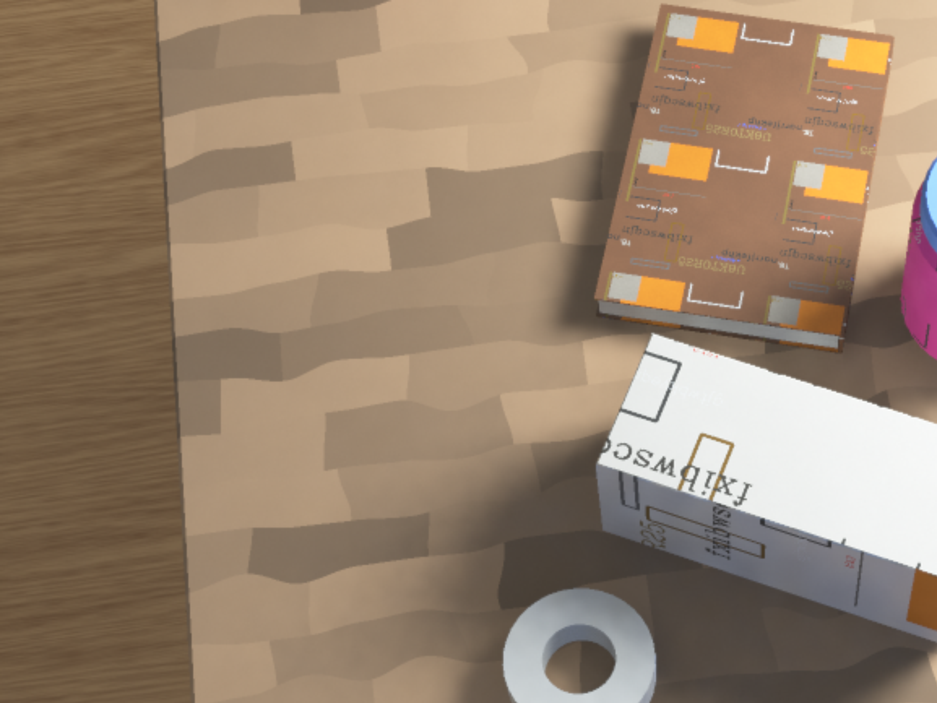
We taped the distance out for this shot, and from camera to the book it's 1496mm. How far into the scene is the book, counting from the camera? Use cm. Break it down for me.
Depth = 149.6 cm (from the question)
Answer: 149.6 cm
